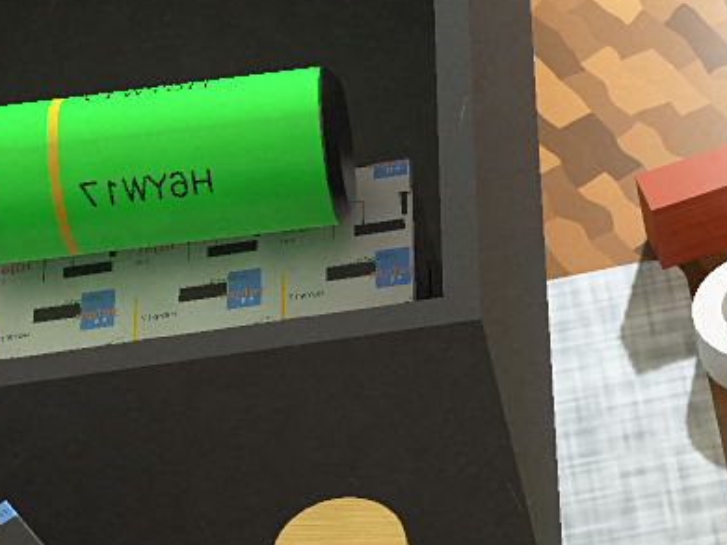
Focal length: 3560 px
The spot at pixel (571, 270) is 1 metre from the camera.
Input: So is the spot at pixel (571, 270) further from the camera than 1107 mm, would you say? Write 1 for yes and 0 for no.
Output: 0
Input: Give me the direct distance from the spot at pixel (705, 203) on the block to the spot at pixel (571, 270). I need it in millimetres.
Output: 45 mm.
